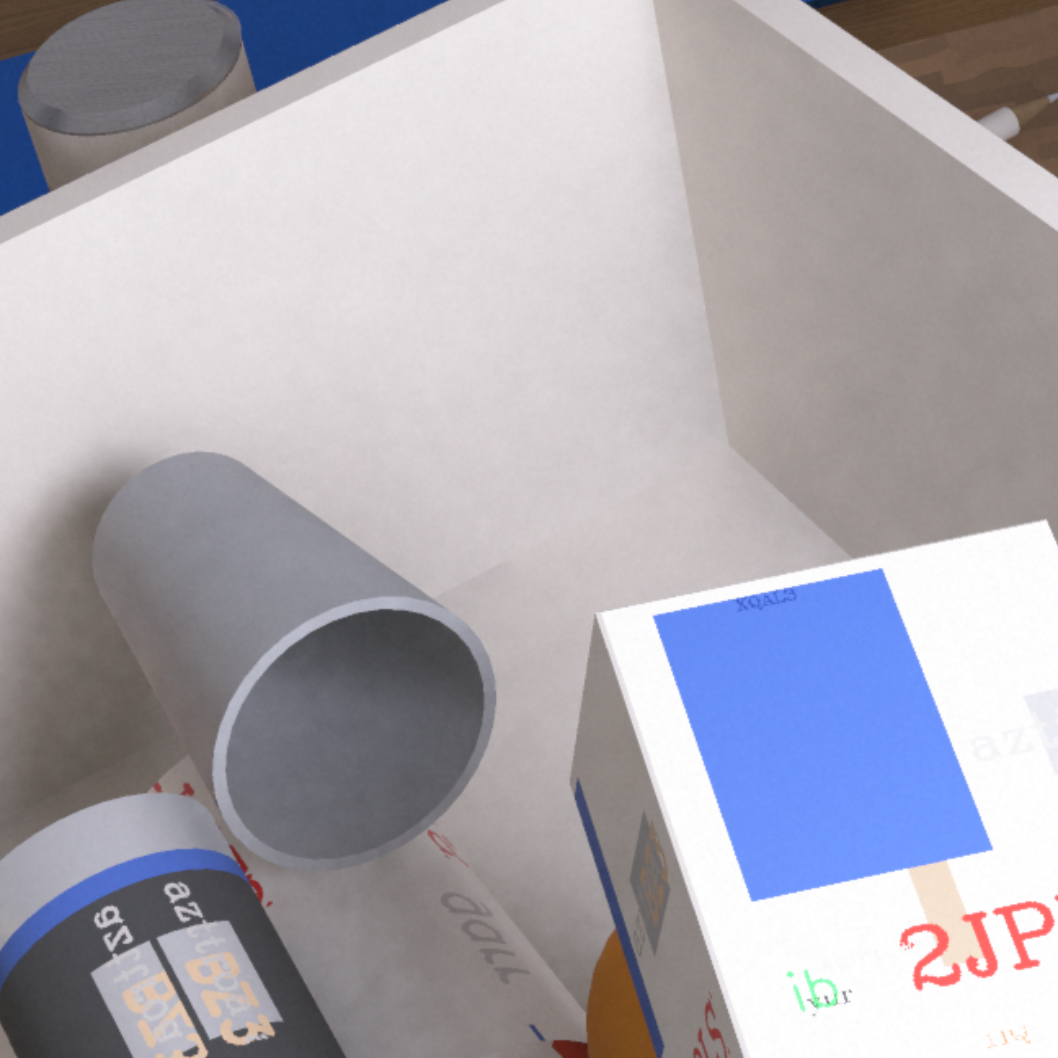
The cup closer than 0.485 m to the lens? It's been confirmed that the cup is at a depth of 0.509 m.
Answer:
no
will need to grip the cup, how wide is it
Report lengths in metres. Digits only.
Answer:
0.045
